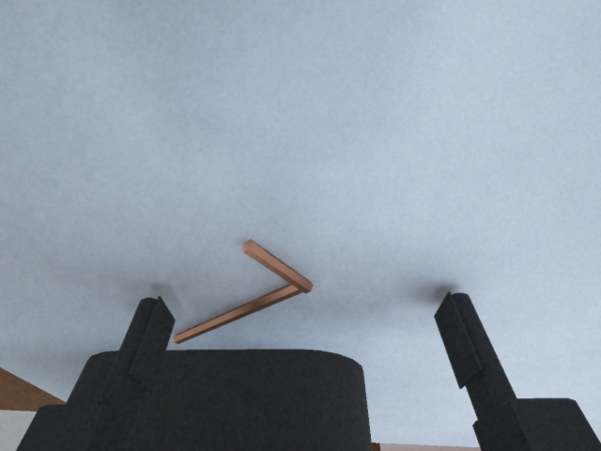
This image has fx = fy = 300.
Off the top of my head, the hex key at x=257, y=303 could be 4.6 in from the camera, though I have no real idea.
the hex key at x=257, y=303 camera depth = 4.8 in.
